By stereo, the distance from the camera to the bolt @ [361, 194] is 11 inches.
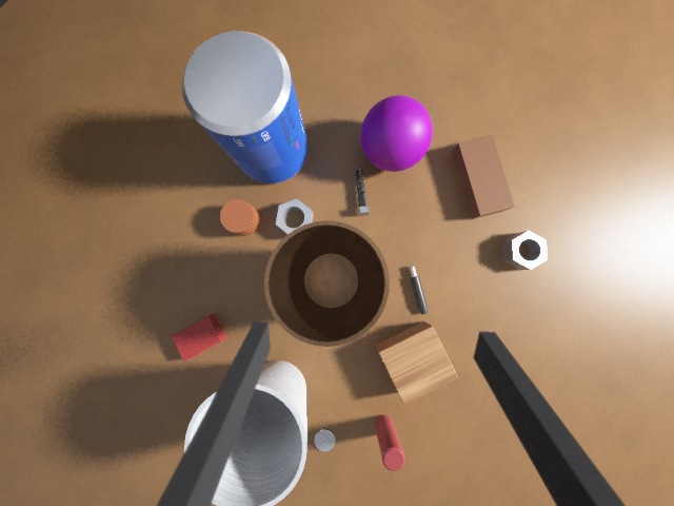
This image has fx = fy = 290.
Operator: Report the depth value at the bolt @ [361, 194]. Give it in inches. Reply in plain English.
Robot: 11 inches.
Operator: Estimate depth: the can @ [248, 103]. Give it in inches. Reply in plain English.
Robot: The depth is 7 inches.
